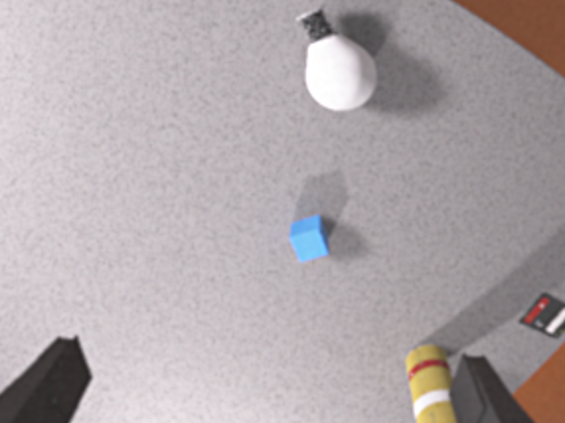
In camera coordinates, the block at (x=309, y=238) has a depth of 42 centimetres.
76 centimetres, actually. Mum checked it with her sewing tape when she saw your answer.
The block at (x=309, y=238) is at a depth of 76 centimetres.
